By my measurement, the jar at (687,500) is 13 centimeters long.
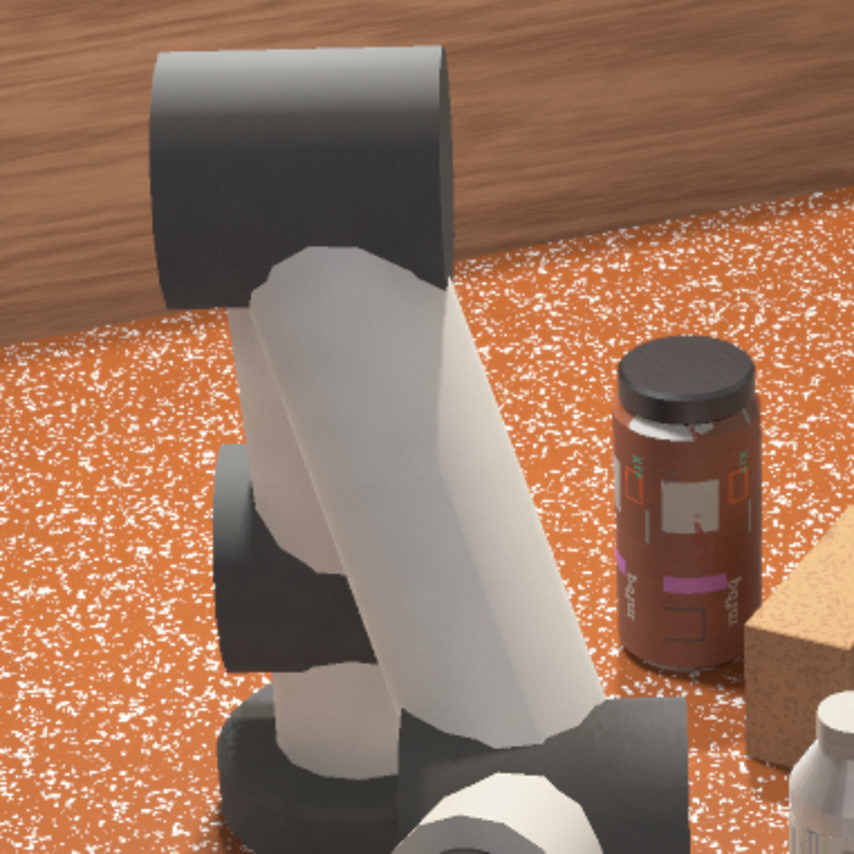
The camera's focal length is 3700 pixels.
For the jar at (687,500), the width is 6 centimeters.
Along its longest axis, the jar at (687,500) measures 13 centimeters.
